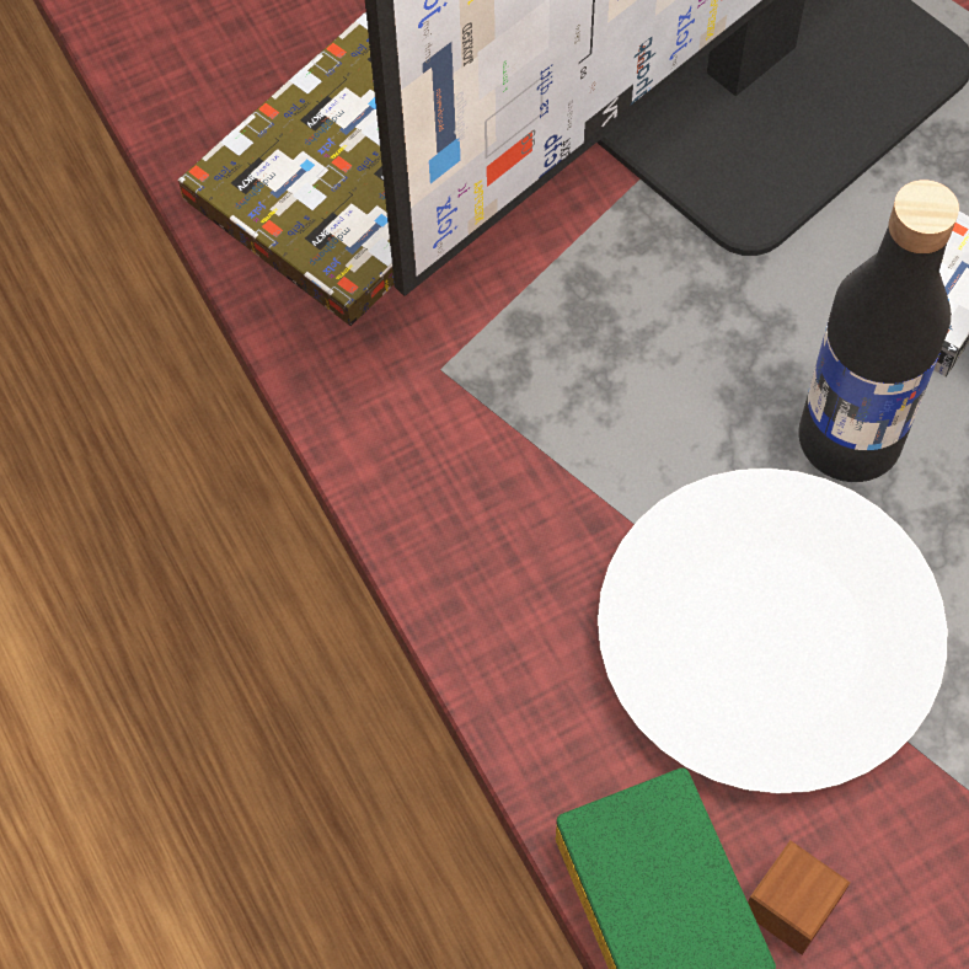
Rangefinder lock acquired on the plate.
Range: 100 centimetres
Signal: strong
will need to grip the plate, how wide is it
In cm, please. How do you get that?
Depth = 100.0 cm (as stated)
Edges: (599, 630), (946, 630)
Apparent size = 946 - 599 = 347 px
Focal length ~ 1960 px
Actual size = depth * apparent size / focal length = 100.0 * 347 / 1960 = 17.7 cm
